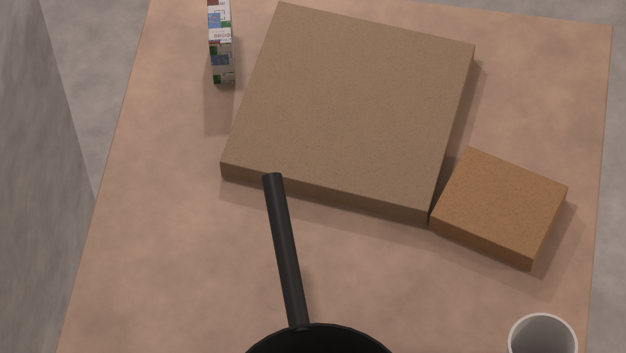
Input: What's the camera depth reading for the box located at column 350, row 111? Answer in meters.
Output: Approx. 1.79 m
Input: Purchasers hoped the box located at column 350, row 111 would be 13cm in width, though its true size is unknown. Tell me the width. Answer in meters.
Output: Approx. 0.25 m
